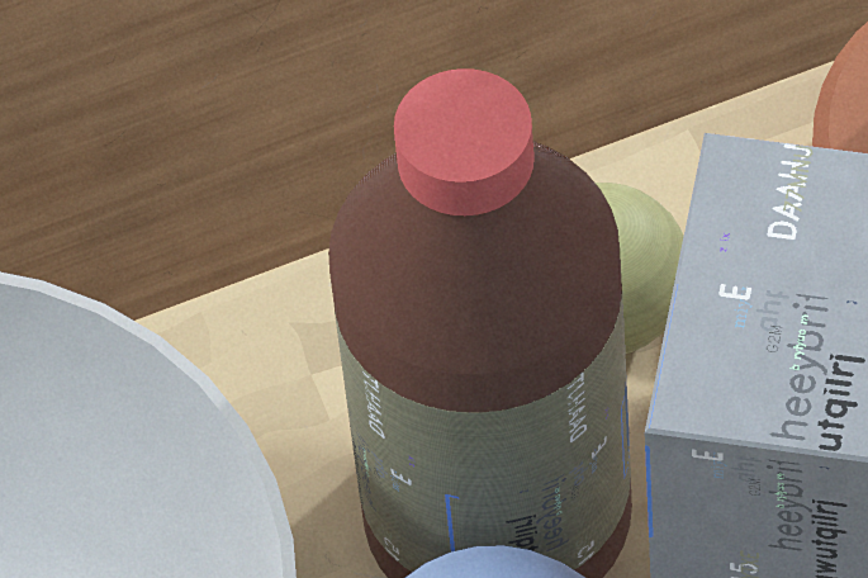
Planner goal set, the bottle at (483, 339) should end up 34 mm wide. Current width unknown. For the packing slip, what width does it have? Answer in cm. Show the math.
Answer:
Depth ≈ 115.6 cm
Endpoints: (338, 336), (622, 322)
Size in the image = √((622 − 338)² + (336 − 322)²) = 284 px
Focal length ≈ 5110 px
Physical size = depth × size in the image ÷ focal length = 115.6 × 284 ÷ 5110 = 6.4 cm
